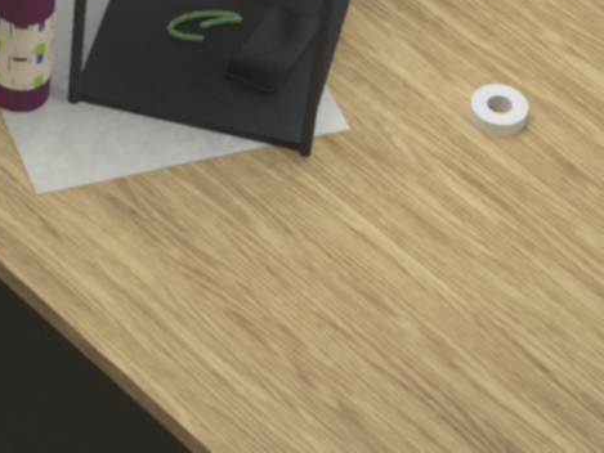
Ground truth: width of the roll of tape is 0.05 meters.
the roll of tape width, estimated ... 0.05 meters
